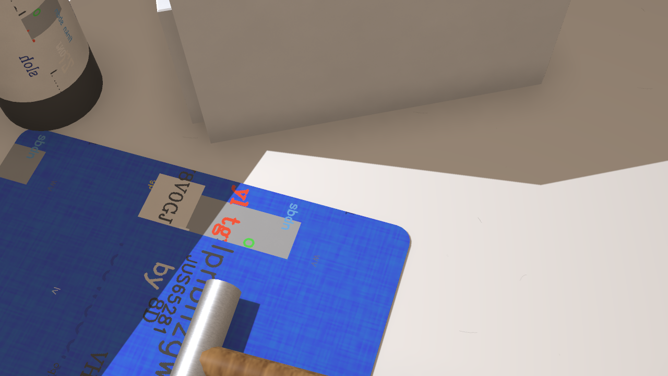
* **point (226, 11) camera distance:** 19.6 inches
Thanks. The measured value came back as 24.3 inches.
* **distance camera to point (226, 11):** 24.3 inches
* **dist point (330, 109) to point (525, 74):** 8.2 inches
